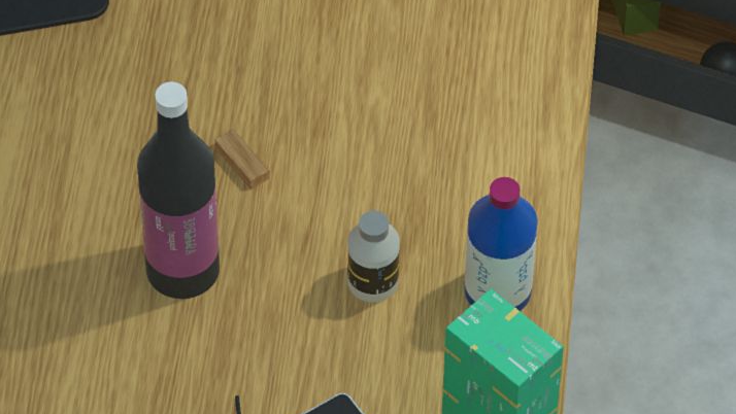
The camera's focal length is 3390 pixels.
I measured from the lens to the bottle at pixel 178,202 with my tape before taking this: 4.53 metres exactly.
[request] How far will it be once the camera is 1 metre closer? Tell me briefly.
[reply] It works out to 3.53 metres.
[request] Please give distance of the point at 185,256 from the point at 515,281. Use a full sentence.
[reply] The vector from the point at 185,256 to the point at 515,281 has a length of 0.45 metres.
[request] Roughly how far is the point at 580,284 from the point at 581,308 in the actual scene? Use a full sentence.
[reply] The Euclidean distance from the point at 580,284 to the point at 581,308 measures 0.05 metres.
